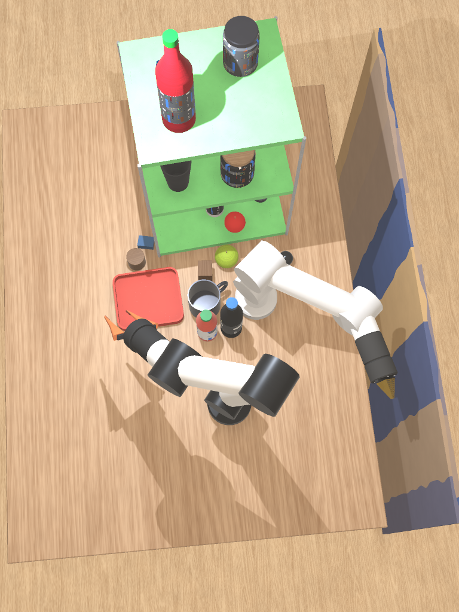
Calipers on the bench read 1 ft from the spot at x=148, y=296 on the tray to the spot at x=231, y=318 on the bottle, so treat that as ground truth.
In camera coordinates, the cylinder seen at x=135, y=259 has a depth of 7.6 ft.
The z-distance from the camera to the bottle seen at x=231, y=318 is 7 ft.
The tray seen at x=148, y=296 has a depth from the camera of 7.6 ft.
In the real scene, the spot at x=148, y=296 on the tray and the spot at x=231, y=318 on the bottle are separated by 1 ft, point to point.
